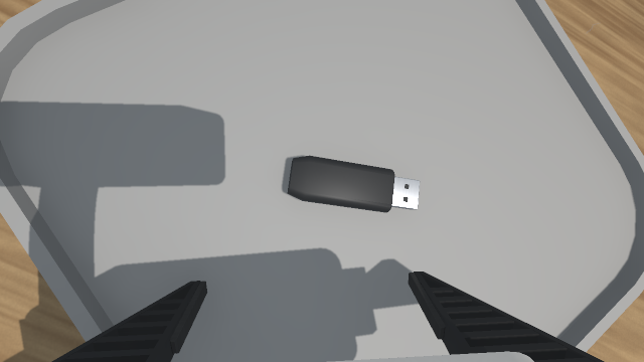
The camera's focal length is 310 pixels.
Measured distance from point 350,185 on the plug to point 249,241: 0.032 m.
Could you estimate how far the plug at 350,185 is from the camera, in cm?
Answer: approx. 8.6 cm
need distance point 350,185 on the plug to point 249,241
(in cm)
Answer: 3.2 cm
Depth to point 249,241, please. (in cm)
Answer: approx. 8.5 cm
